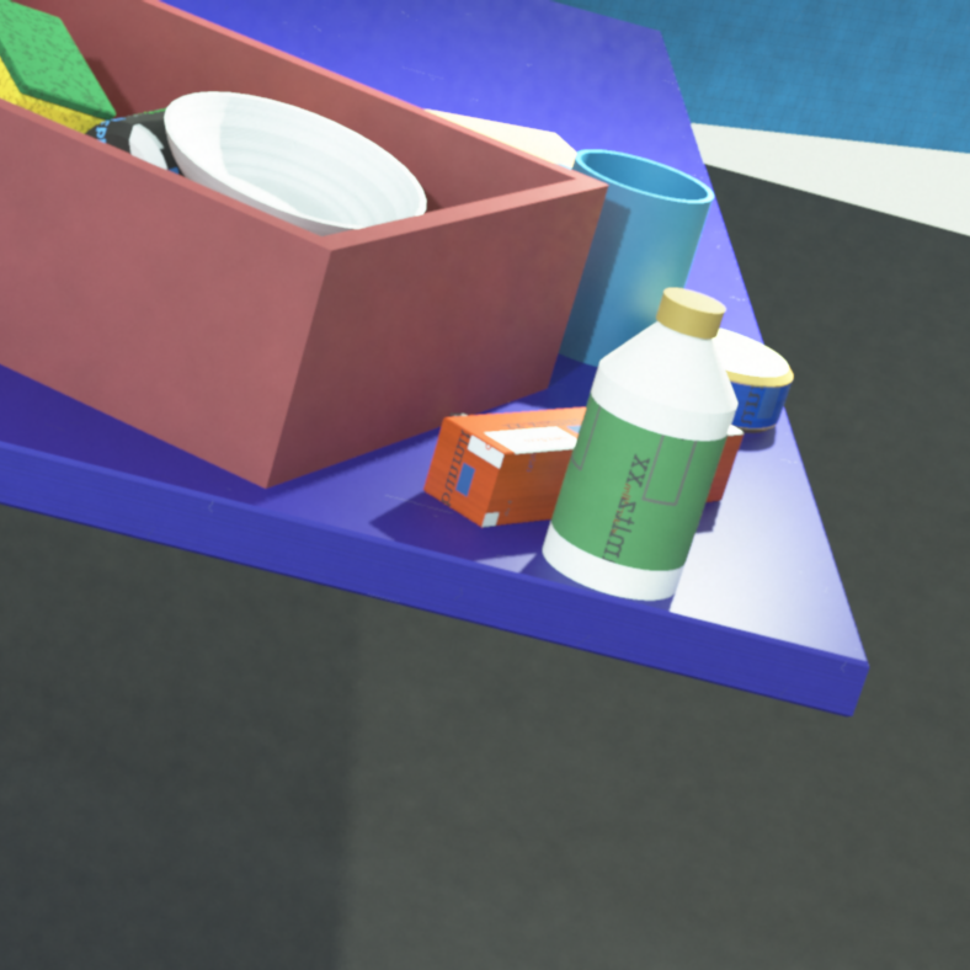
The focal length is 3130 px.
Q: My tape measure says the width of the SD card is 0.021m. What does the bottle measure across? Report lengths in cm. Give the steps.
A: Distance: about 145.2 cm
Opposite edges: (583, 420), (717, 463)
Size in the image = sqrt((717 - 583)^2 + (463 - 420)^2) = 141 px
True size = distance * size in the image / focal length = 145.2 * 141 / 3130 = 6.5 cm
